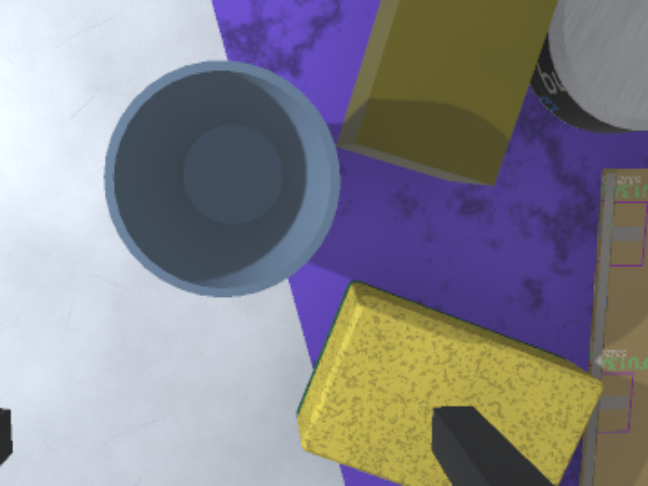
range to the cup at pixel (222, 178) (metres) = 0.275
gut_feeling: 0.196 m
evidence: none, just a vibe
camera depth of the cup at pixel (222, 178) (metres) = 0.275
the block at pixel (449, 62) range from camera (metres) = 0.23
